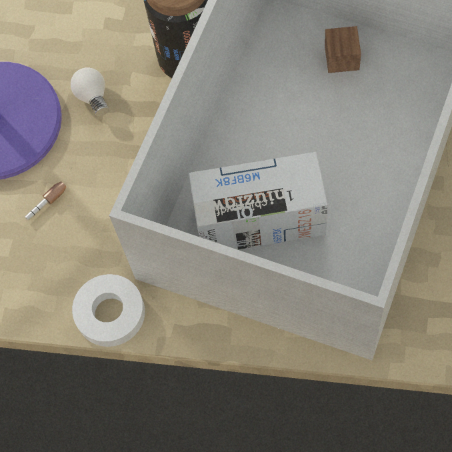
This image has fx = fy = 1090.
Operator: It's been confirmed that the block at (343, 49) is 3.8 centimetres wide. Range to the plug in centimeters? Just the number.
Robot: 117.7
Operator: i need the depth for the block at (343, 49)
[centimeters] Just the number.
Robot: 121.4
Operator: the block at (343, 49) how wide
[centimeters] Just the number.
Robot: 3.8
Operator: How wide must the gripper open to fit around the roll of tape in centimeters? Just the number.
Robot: 7.1
